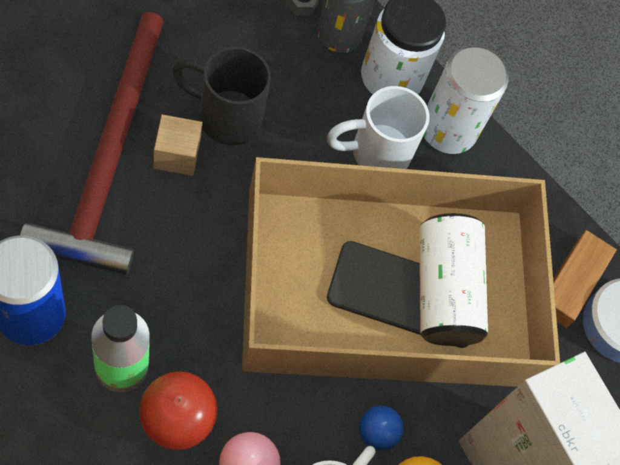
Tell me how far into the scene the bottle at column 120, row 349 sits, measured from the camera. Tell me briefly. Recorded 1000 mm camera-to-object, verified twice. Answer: 1000 mm from the camera.
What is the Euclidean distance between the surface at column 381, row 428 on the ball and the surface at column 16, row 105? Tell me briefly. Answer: I get 526 mm.
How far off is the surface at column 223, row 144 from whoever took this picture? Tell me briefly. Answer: It's 1226 mm away.
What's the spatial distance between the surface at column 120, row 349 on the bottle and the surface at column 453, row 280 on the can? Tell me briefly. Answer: 337 mm
